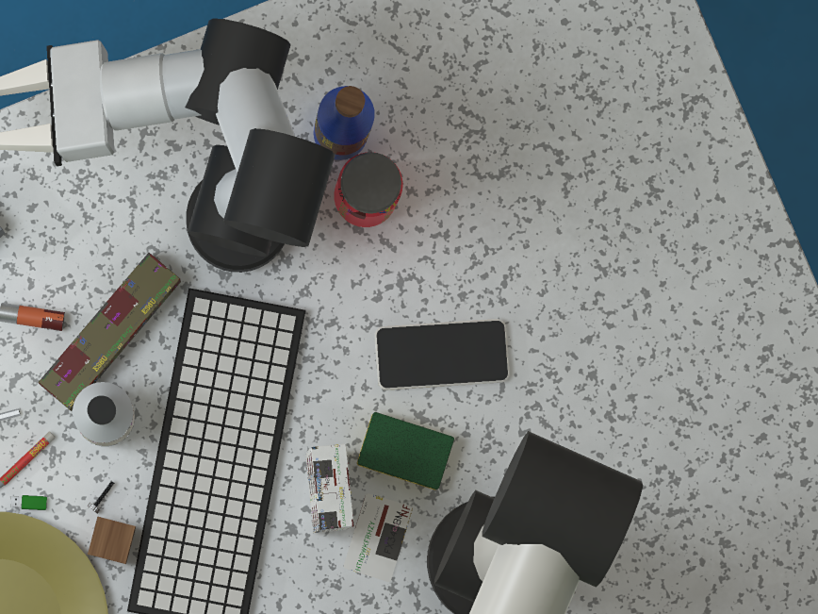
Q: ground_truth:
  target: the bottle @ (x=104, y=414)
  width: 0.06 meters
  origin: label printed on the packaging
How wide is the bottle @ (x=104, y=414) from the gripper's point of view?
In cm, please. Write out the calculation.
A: Physical size = 6.0 cm (given)
There's nothing to calculate: the width is 6.0 cm.
